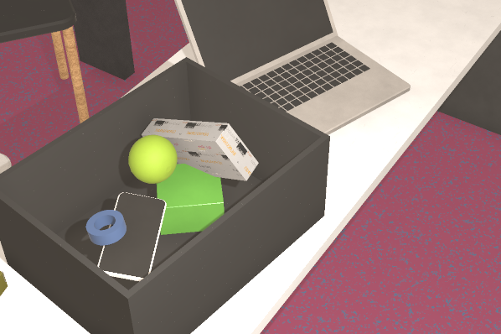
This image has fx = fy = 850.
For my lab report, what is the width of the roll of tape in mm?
roughly 54 millimetres
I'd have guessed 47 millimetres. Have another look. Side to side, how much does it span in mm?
The roll of tape: about 54 millimetres.
